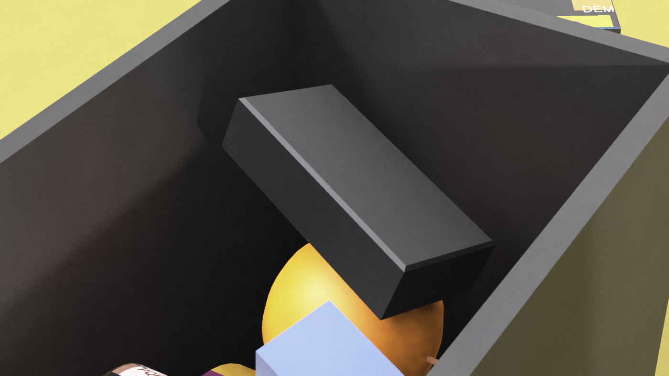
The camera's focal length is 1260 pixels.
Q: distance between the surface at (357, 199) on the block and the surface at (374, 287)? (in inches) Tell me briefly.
Looks like 1.3 in.

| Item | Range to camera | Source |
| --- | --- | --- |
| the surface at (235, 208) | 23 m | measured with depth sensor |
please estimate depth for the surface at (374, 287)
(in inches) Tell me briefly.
18.1 in from the camera.

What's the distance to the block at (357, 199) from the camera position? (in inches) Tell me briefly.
18.5 in from the camera.

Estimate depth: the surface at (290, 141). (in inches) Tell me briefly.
That's 19.1 in.

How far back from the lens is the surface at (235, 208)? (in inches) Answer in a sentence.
About 23.3 in, going by the photo. Is 23 m a typo?

